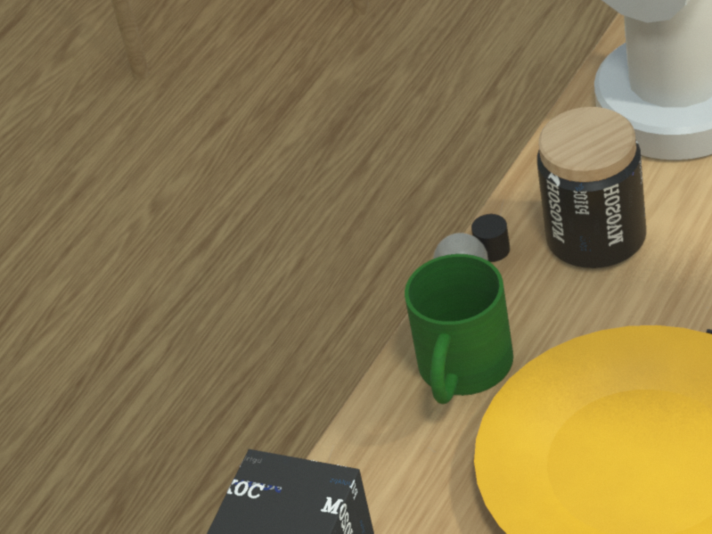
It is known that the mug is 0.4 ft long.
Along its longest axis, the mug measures 0.4 ft.
